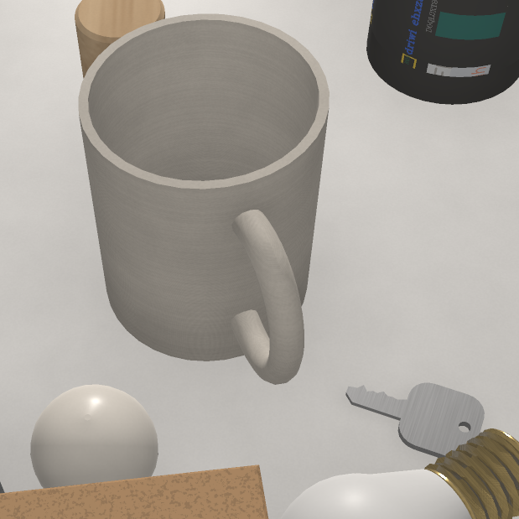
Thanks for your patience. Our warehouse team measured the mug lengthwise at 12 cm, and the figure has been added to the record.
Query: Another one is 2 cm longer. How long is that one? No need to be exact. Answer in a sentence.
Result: That would be 14 cm.
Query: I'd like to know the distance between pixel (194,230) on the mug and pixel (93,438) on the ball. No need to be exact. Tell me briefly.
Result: 7 cm
